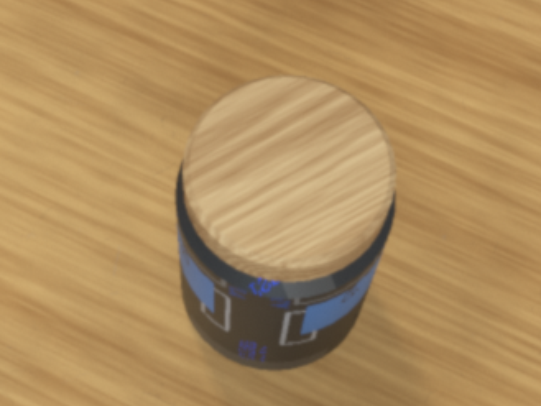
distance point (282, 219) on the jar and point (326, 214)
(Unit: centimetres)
1.2 centimetres

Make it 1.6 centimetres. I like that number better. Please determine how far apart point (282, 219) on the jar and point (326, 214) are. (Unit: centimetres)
1.2 centimetres

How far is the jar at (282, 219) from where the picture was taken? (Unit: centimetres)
32 centimetres

